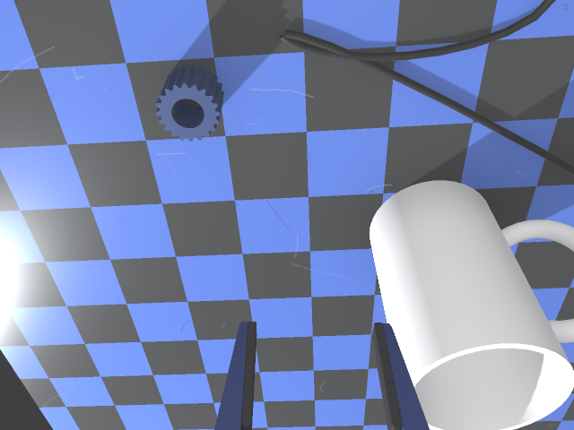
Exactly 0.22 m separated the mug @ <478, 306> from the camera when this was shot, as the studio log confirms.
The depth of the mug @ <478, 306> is 0.22 m.
